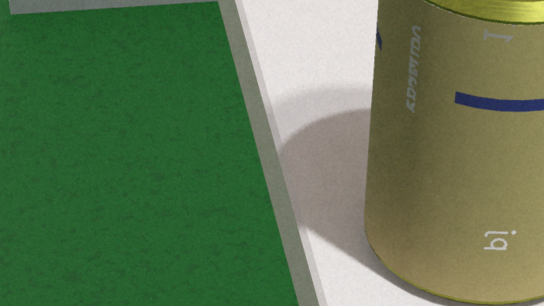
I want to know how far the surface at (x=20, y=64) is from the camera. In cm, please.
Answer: 236.8
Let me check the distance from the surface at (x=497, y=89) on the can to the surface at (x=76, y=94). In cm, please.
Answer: 168.8
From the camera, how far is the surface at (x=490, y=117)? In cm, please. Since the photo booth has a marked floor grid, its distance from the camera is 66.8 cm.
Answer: 66.8
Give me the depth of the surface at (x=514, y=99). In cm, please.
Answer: 66.4
